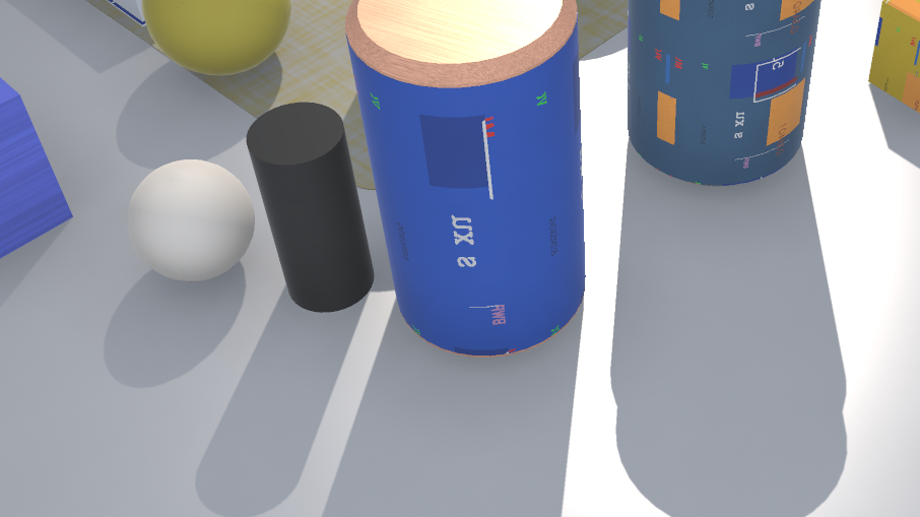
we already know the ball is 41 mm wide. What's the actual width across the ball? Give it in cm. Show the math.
True size = 4.1 cm (your figure)
Answer: 4.1 cm
